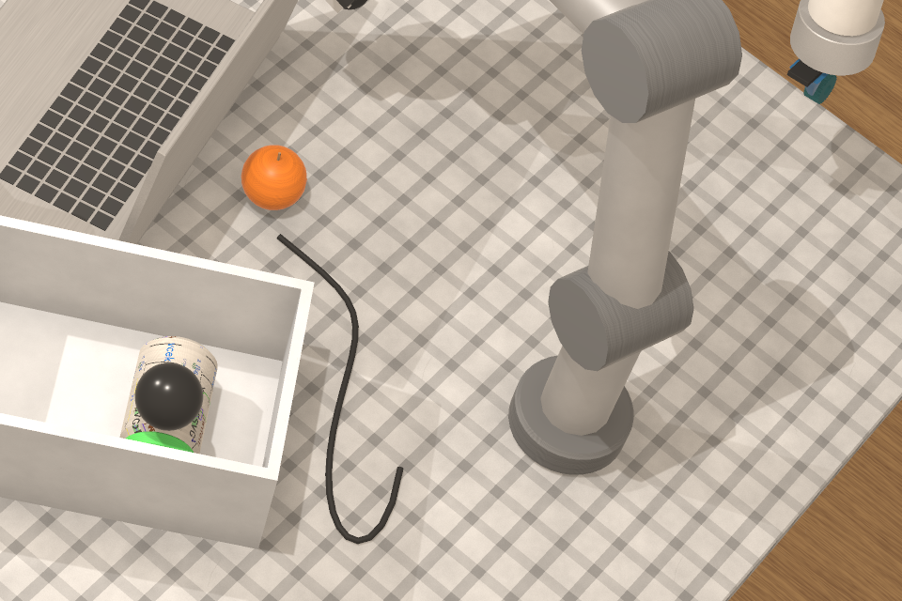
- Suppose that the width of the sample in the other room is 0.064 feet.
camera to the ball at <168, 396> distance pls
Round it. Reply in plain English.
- In camera coordinates, the ball at <168, 396> has a depth of 7 feet.
